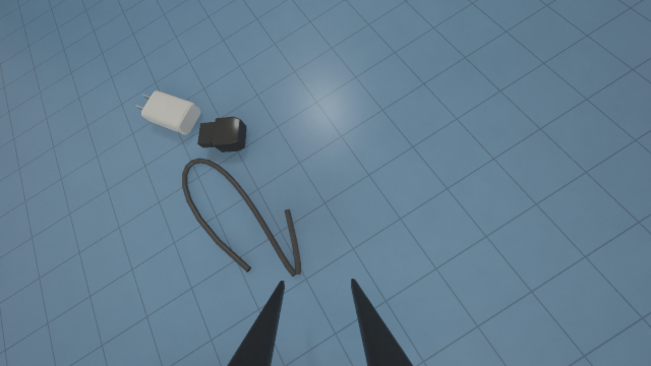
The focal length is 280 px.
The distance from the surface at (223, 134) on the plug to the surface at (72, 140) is 18.5 cm.
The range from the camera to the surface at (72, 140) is 29.1 cm.
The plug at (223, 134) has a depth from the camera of 23.9 cm.
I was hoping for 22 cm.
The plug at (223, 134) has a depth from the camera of 23.9 cm.
